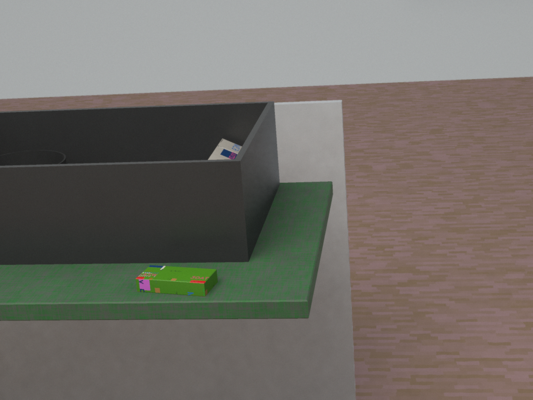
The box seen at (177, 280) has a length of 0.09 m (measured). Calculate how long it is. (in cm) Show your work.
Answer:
True span ~ 9.0 cm (as stated)
There's nothing to calculate: the length is 9.0 cm.
